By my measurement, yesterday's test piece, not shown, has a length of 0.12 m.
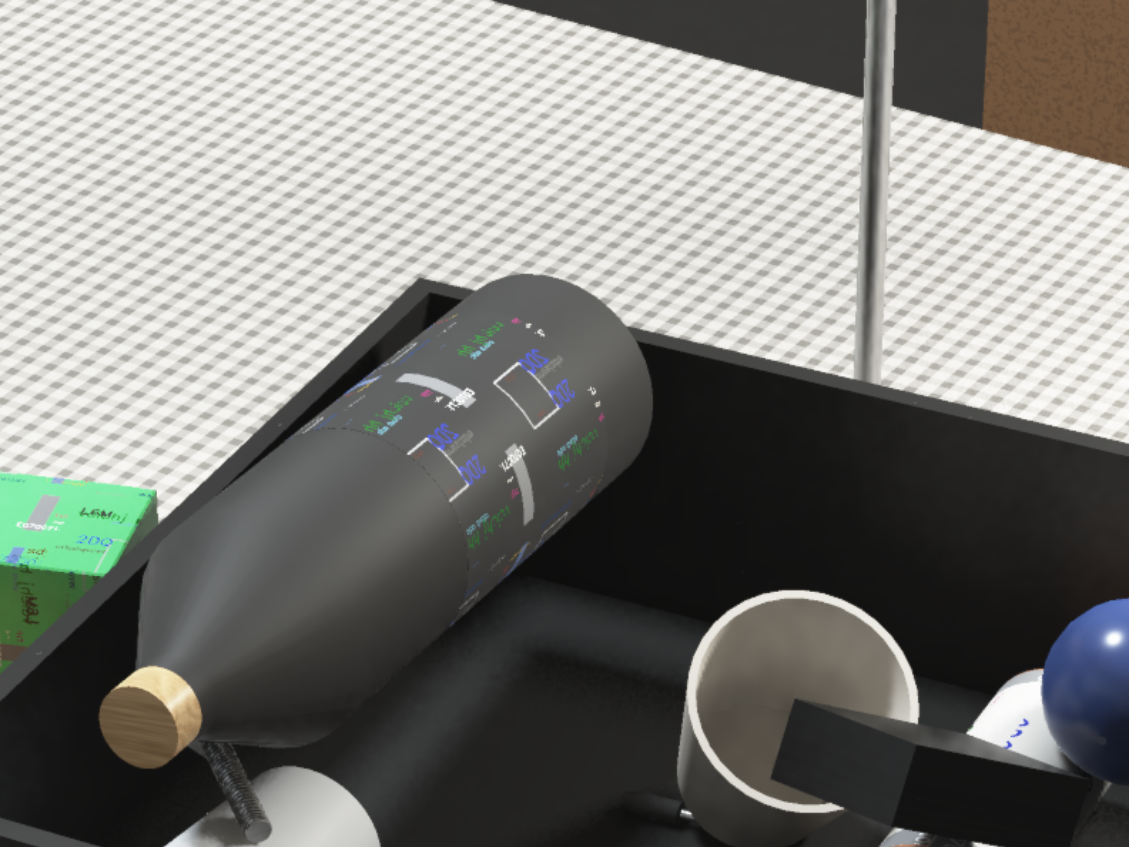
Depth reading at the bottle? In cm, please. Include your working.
Physical size ≈ 8.6 cm
Endpoints: (284, 442), (448, 627)
Size in pixels = √((448 − 284)² + (627 − 442)²) = 247 px
Focal length ≈ 5340 px
Distance from the camera = focal length × physical size / size in pixels = 5340 × 8.6 / 247 = 185.9 cm
